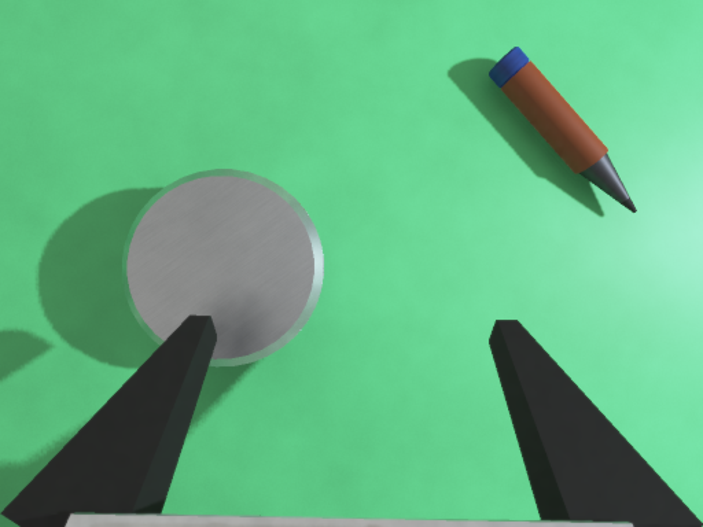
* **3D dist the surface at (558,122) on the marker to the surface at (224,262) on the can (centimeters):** 17.4
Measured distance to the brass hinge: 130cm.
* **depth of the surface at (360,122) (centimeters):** 21.2
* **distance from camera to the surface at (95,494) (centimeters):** 9.5
